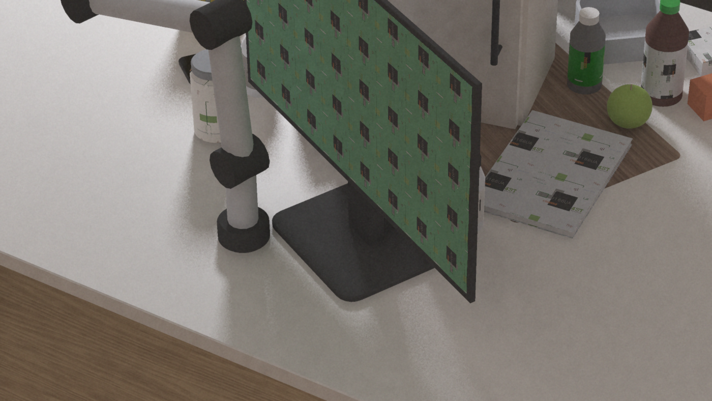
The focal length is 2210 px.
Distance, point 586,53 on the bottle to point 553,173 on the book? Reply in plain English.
Straight line: 0.23 m.
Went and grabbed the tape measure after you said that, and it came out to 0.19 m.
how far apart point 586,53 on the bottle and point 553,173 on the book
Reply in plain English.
It comes to 0.19 m.
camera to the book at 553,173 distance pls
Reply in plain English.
That's 2.74 m.
